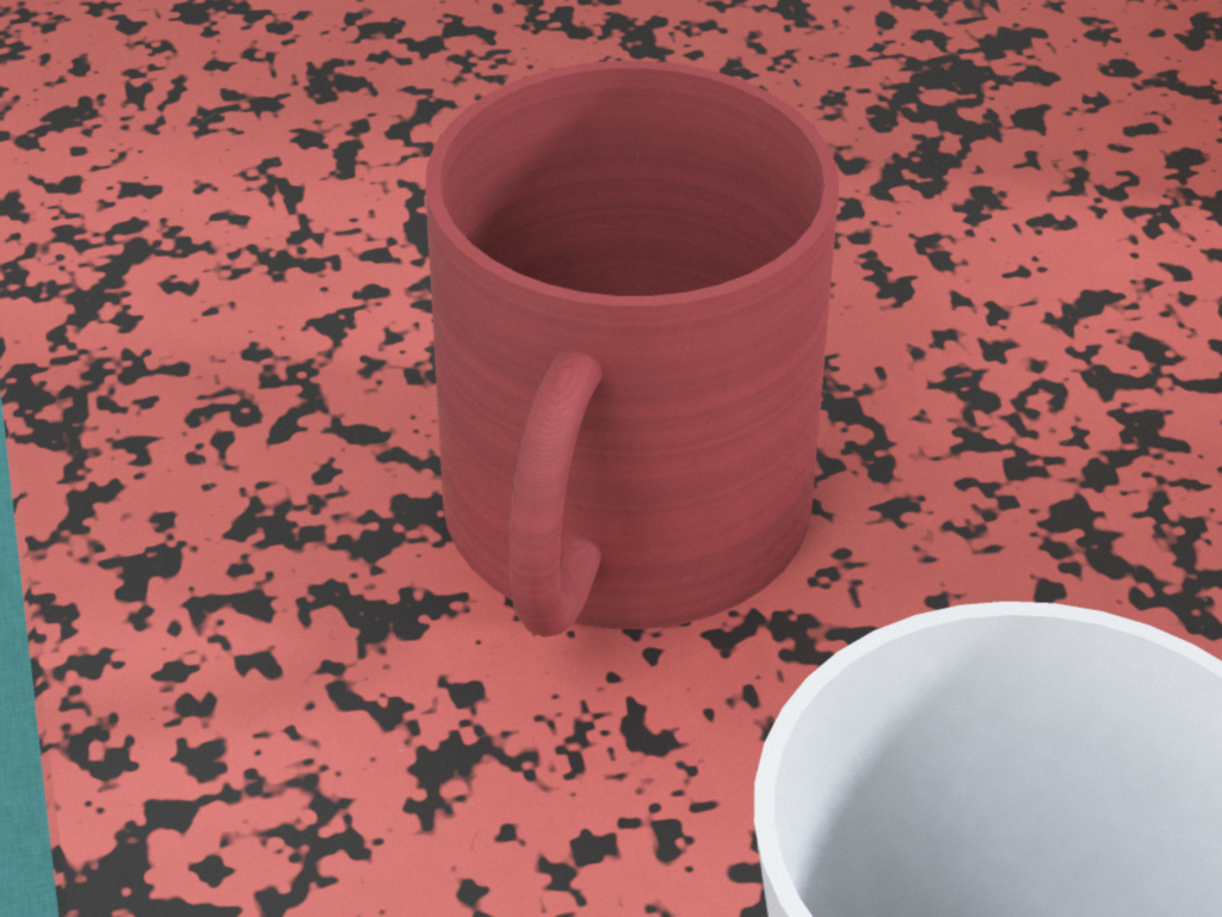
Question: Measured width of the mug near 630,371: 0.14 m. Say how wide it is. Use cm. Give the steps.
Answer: True size = 14.0 cm (from the question)
There's nothing to calculate: the width is 14.0 cm.
